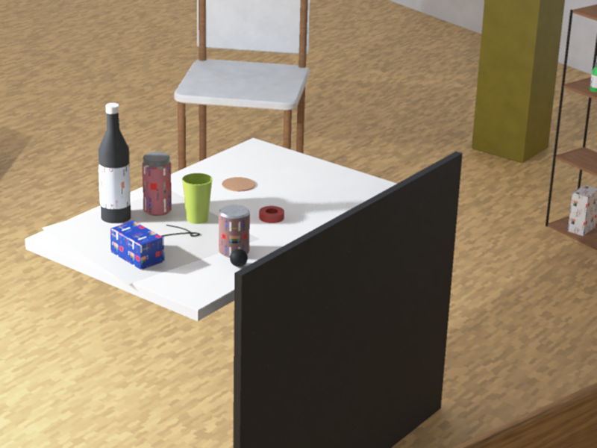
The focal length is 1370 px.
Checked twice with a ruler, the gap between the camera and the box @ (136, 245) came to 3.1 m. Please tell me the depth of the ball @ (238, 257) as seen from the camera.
3.12 m
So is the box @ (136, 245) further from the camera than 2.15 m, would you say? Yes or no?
yes
